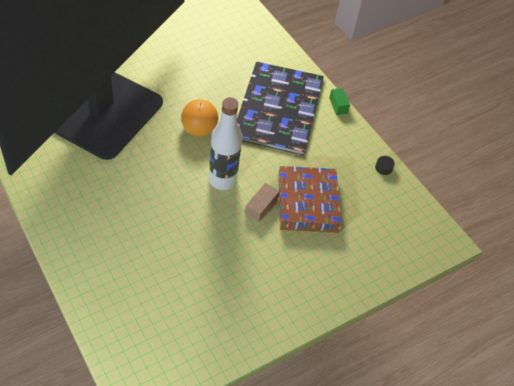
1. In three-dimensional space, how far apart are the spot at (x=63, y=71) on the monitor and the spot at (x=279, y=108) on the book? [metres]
0.51
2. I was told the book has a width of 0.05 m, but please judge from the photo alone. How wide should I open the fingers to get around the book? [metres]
0.16
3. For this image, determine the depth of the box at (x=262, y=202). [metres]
1.45
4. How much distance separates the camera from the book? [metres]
1.62
